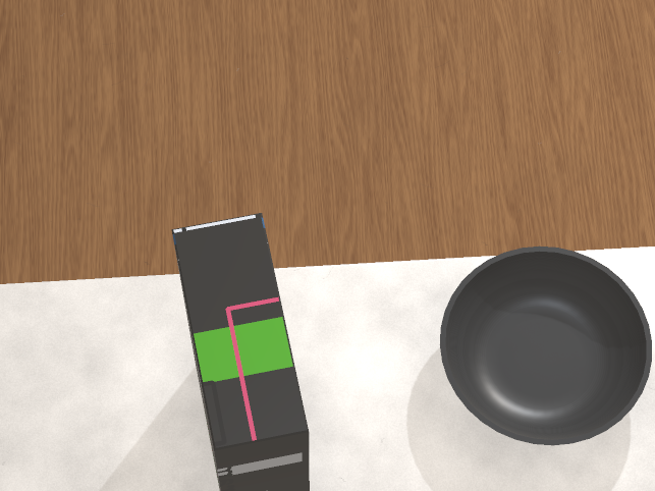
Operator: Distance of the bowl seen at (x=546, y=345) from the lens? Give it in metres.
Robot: Approx. 0.955 meters.
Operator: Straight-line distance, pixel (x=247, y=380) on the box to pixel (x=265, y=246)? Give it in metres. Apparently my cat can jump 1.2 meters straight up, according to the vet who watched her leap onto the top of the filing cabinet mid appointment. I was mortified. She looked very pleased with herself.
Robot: Approx. 0.063 meters.
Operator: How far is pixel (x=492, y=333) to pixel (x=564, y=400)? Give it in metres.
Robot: Approx. 0.053 meters.
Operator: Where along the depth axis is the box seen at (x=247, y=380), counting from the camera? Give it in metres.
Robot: Approx. 0.763 meters.
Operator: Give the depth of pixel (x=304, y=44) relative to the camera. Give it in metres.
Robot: Approx. 1.987 meters.
